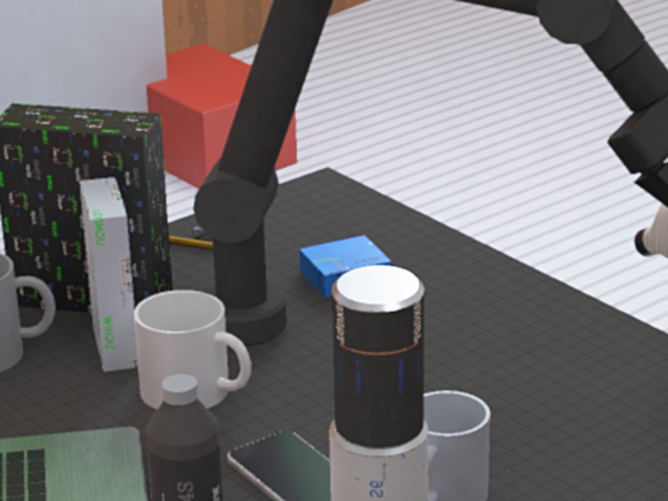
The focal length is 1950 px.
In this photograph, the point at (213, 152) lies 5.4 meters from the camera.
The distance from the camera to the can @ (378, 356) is 1.65 meters.
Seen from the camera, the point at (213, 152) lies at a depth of 5.4 meters.
